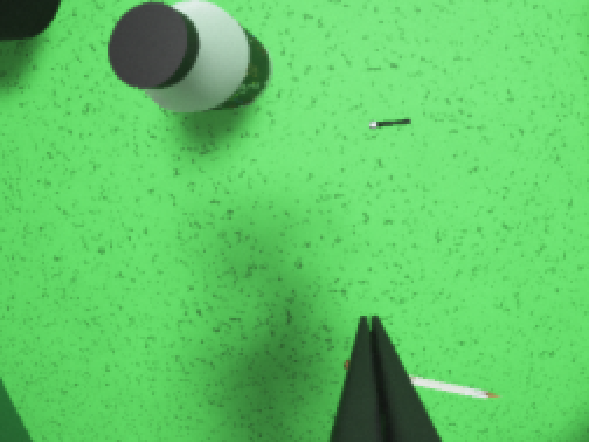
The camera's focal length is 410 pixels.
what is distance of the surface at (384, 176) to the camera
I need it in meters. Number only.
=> 0.263
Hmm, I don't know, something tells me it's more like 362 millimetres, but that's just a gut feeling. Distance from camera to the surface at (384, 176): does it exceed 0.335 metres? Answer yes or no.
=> no
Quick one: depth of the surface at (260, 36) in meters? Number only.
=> 0.243
